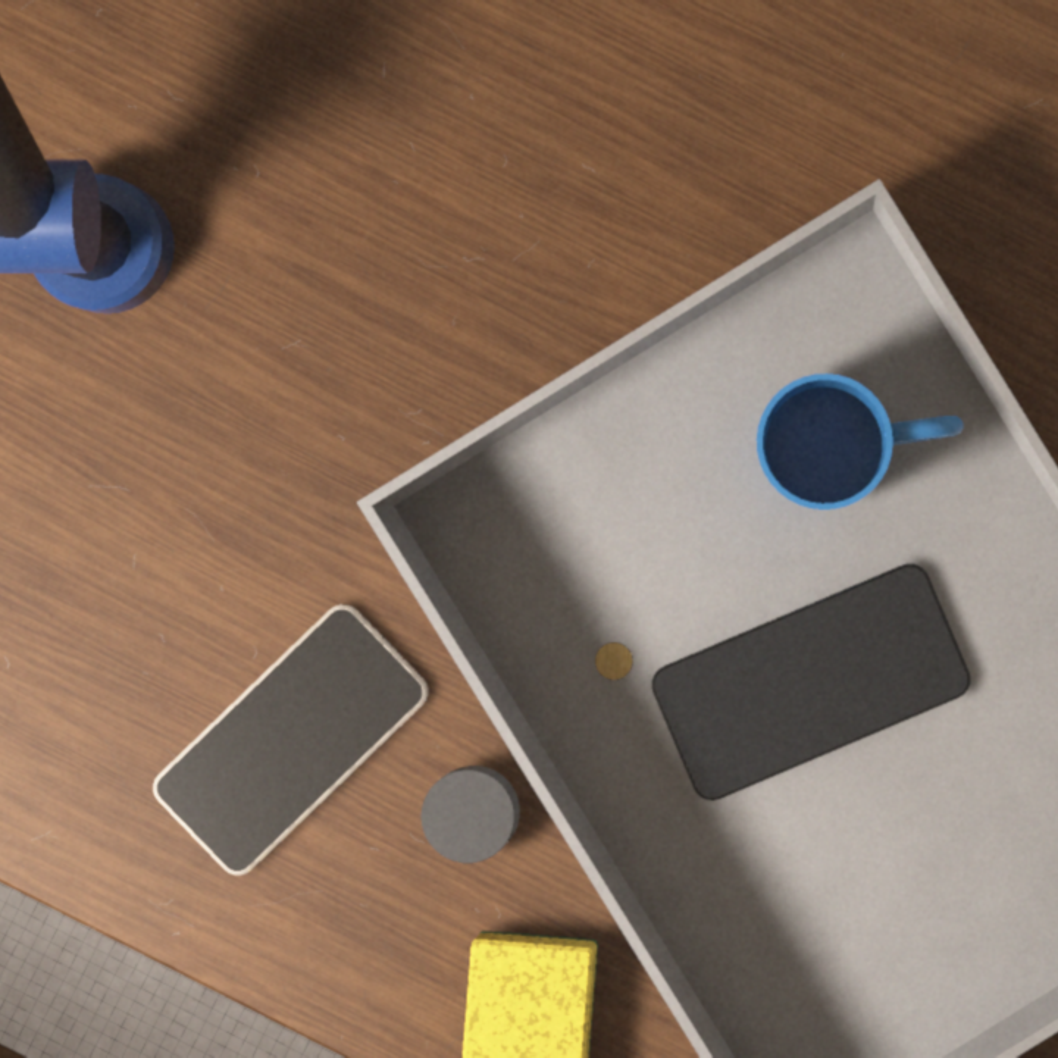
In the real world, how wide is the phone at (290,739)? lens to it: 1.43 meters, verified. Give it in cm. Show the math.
Depth ≈ 143.0 cm (as stated)
Edge pixels: (245, 692), (336, 787)
Span in the image = √((336 - 245)² + (787 - 692)²) = 132 px
Focal length ≈ 2800 px
Physical span = depth × span in the image / focal length = 143.0 × 132 / 2800 = 6.7 cm
